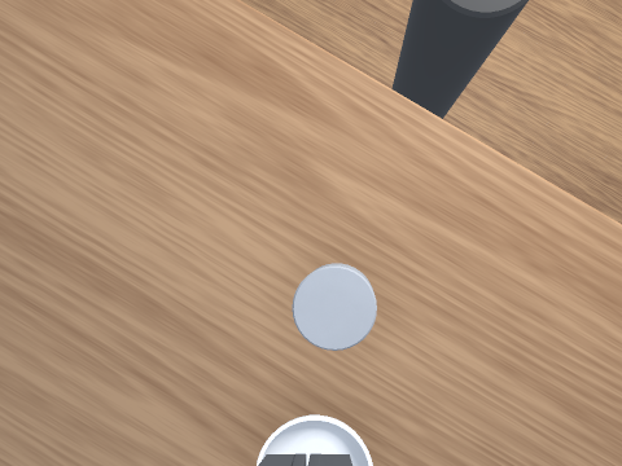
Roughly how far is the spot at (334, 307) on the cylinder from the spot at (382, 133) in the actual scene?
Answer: 0.14 meters
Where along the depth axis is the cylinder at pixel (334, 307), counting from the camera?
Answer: 0.36 meters
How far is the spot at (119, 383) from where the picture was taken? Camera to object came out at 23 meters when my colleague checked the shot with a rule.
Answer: 23 meters can't be right. It looks like about 0.414 meters.
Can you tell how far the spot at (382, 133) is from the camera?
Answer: 0.397 meters
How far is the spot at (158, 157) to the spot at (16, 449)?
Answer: 0.255 meters
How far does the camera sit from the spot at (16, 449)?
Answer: 0.421 meters
